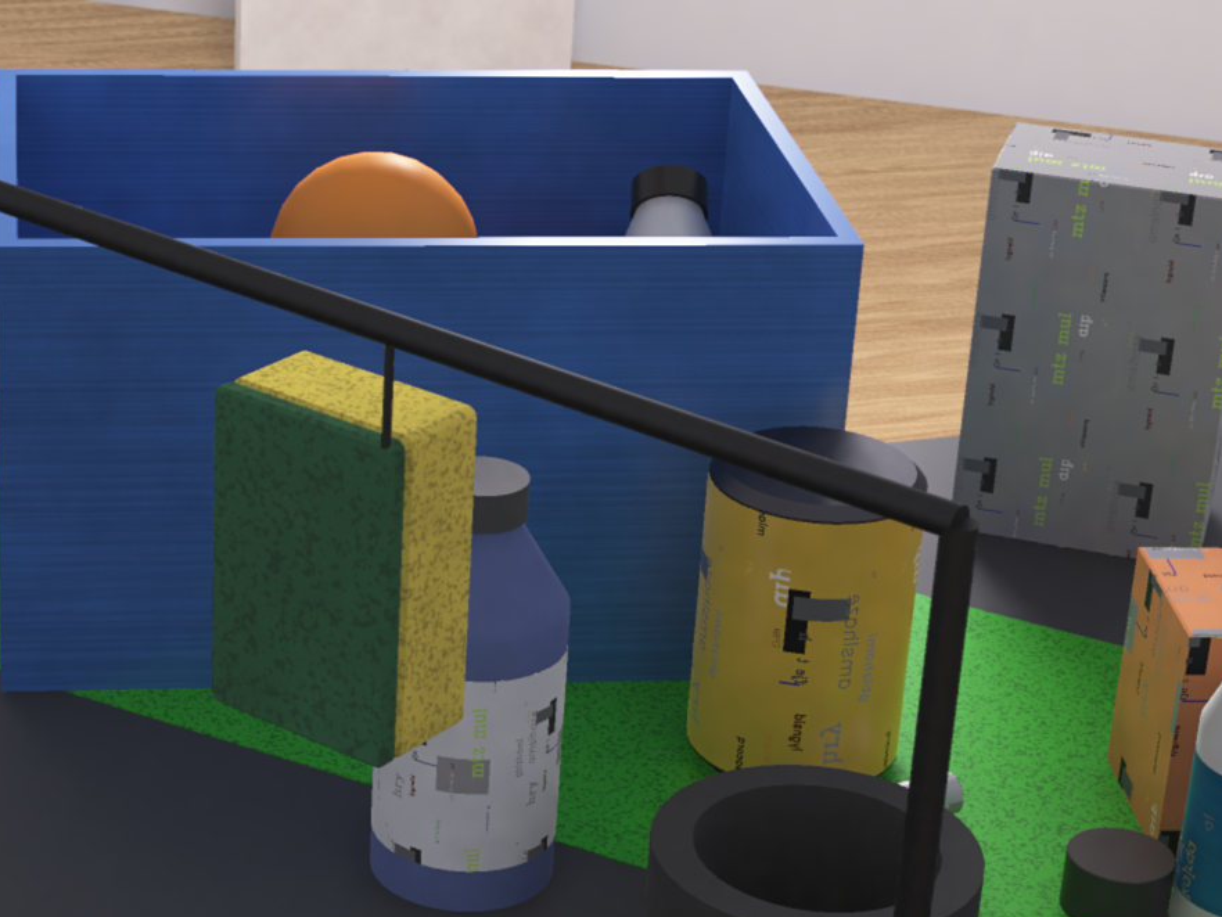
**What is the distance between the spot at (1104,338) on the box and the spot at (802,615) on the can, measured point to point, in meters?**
0.254

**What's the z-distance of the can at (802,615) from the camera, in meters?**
1.082

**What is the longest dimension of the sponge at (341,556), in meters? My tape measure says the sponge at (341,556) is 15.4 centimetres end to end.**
0.154

